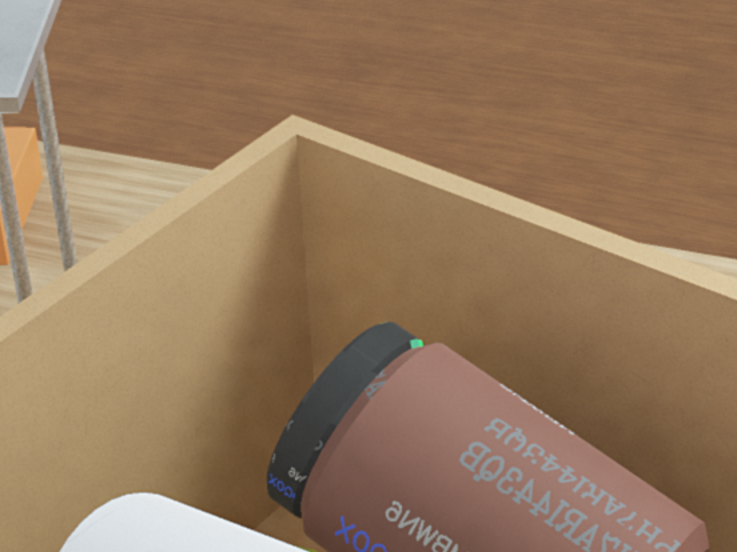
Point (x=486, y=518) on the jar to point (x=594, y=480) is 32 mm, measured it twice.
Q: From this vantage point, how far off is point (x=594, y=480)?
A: 533 mm.
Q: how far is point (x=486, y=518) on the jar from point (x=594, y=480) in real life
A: 32 mm.
